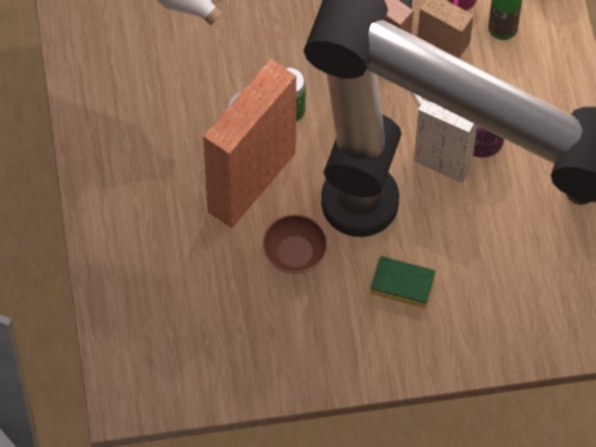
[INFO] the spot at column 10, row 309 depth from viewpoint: 5.63 m.
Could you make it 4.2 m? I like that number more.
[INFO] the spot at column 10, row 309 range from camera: 5.63 m.
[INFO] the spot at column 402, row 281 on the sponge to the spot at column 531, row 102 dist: 0.56 m.
